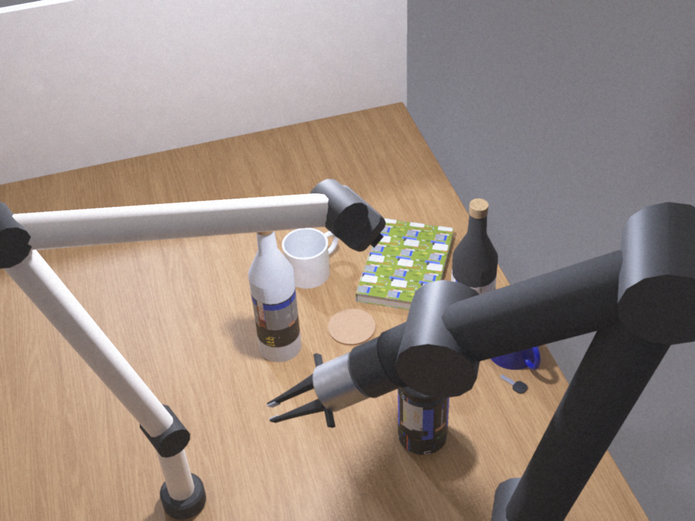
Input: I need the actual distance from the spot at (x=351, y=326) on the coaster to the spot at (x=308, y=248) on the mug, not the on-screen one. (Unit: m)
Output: approx. 0.206 metres
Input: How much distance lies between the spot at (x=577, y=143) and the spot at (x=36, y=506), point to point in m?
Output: approx. 2.217 metres
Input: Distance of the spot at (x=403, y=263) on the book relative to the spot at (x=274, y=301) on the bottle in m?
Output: approx. 0.34 metres
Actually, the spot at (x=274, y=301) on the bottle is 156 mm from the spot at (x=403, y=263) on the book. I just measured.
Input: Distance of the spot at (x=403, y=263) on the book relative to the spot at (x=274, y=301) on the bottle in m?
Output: 0.156 metres
